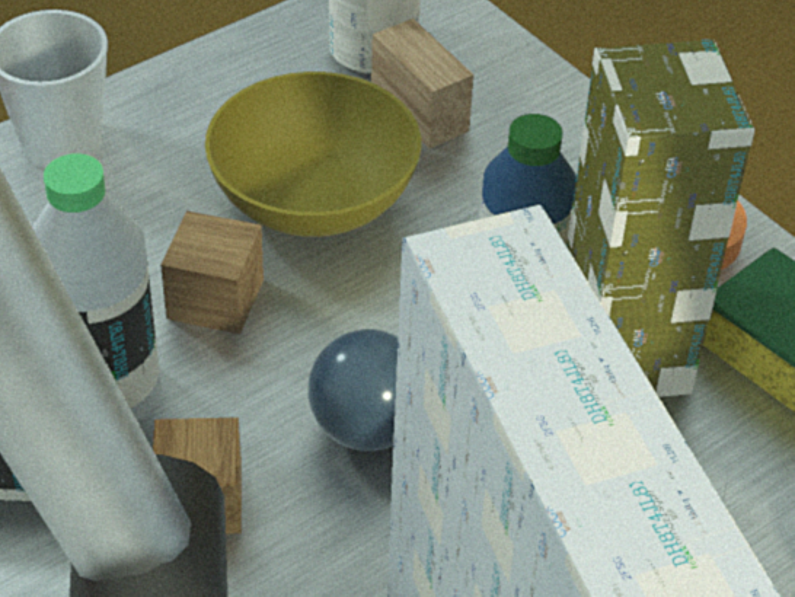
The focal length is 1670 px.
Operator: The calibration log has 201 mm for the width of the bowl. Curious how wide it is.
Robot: 201 mm
